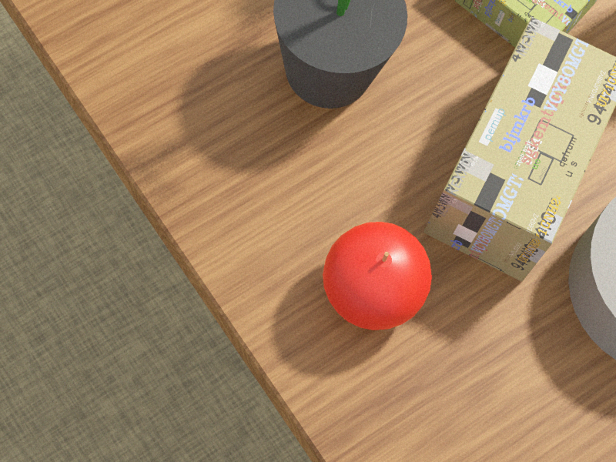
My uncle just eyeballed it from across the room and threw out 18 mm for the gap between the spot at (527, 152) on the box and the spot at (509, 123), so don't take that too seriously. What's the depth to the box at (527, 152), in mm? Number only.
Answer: 753
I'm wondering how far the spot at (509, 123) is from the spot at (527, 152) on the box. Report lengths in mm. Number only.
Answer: 21
